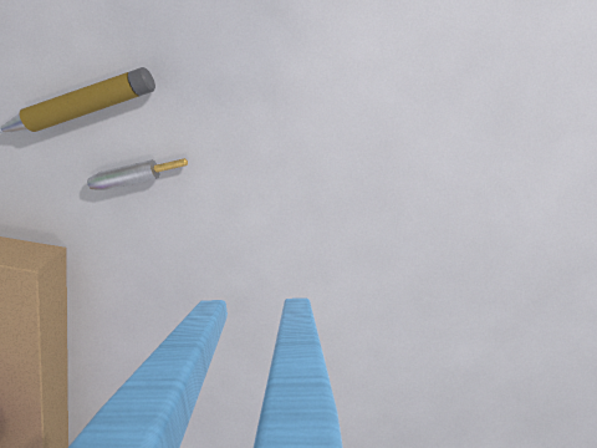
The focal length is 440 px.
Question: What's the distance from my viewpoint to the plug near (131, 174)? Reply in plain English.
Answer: The camera sees the plug near (131, 174) at a depth of 9.3 inches.

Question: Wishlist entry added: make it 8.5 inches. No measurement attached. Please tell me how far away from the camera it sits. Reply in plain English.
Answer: The distance between the lens and the plug near (131, 174) is 9.3 inches.

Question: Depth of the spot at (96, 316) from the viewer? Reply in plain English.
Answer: The spot at (96, 316) has a depth from the camera of 11.1 inches.

